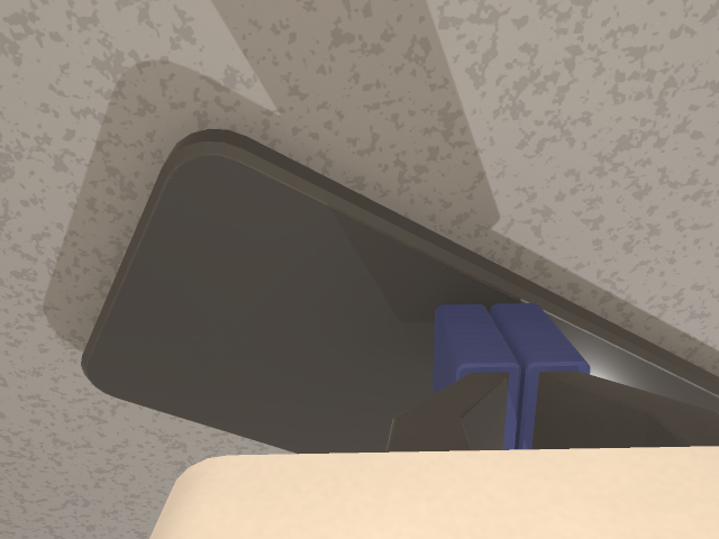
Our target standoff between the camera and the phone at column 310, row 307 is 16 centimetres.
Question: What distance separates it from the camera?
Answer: Roughly 11.7 centimetres from the viewpoint.

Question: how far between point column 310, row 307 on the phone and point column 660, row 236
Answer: They're about 7.6 centimetres apart.

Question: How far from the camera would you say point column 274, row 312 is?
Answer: About 11.8 centimetres from the camera.

